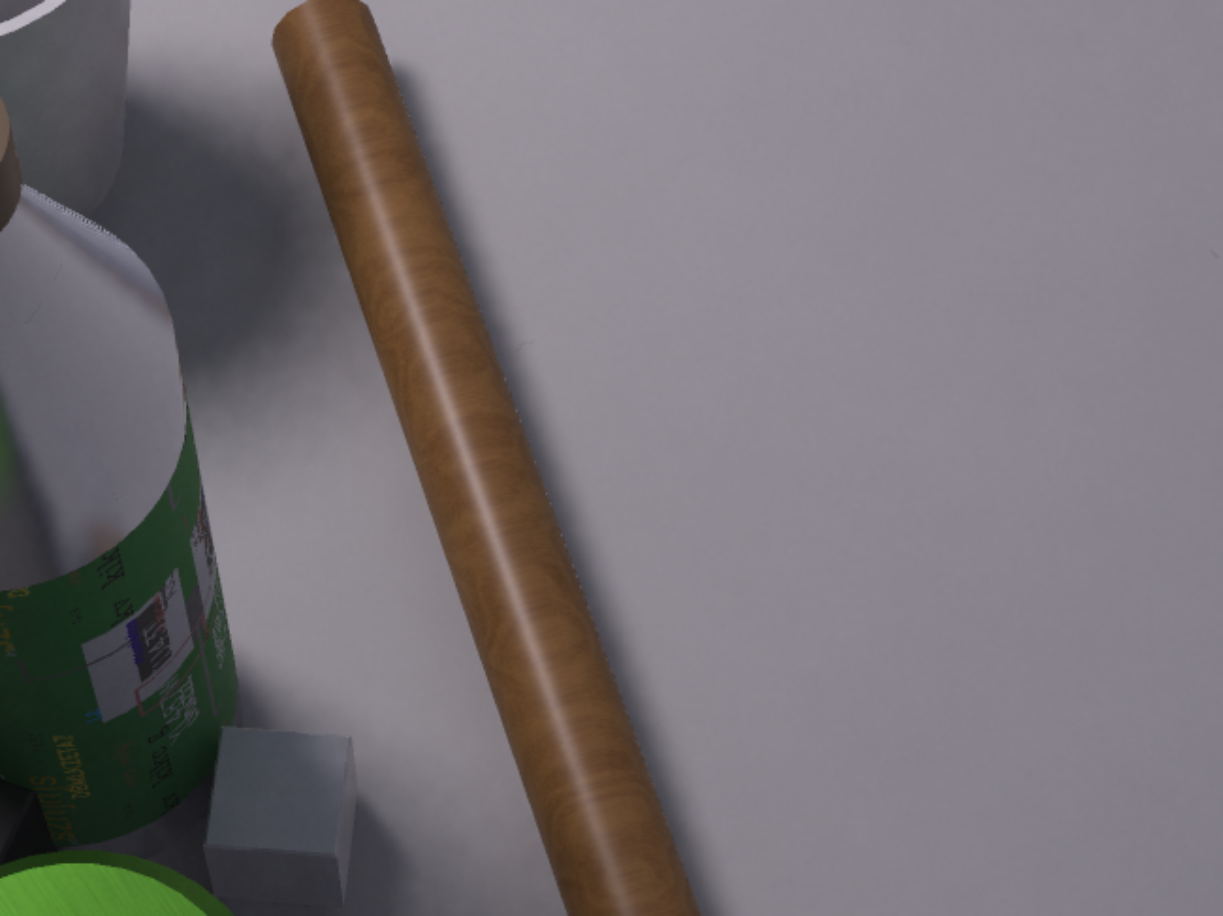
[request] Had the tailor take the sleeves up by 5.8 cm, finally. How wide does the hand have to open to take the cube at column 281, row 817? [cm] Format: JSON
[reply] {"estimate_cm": 2.8}
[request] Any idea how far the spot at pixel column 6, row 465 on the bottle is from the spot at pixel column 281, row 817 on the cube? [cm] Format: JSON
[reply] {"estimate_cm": 12.8}
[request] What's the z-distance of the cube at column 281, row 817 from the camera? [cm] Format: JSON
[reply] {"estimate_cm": 56.6}
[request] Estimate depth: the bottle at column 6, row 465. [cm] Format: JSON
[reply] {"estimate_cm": 46.3}
